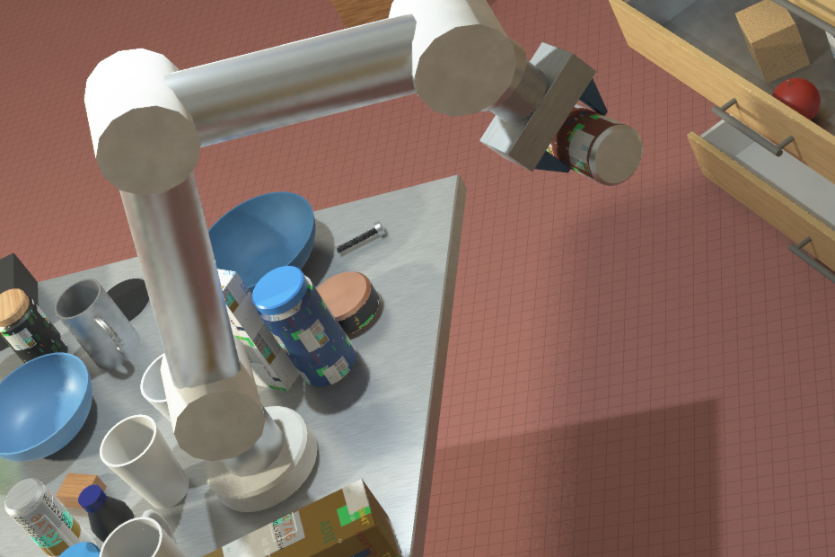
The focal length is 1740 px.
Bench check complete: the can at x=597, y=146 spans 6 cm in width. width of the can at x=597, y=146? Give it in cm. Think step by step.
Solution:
Physical span = 6.0 cm (given)
There's nothing to calculate: the width is 6.0 cm.
